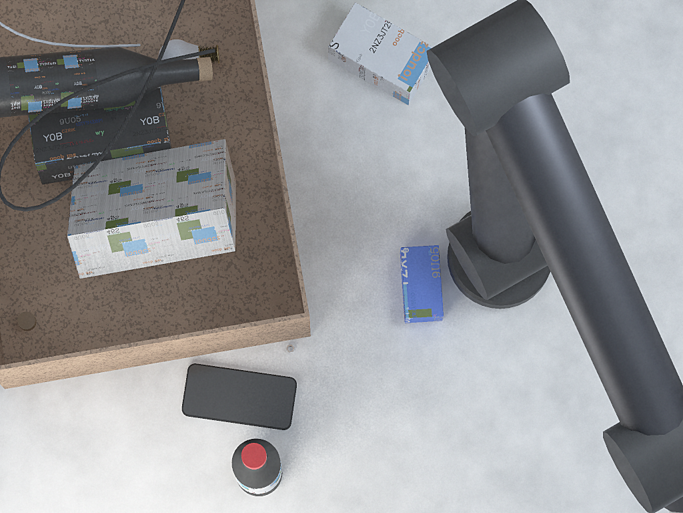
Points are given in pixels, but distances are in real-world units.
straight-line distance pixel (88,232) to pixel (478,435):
0.57 meters
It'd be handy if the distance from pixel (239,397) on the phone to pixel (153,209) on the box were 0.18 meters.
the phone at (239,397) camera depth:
3.31 meters
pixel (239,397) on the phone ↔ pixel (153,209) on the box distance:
0.29 meters
